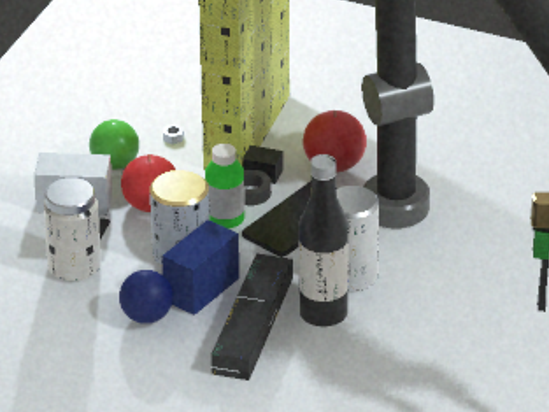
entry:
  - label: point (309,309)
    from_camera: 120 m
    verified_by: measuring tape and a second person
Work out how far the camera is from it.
It looks closer to 3.9 m, so I'd double-check that 120 m.
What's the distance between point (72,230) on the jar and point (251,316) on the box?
~0.25 m
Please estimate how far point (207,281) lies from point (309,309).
~0.13 m
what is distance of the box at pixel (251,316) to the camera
~3.87 m
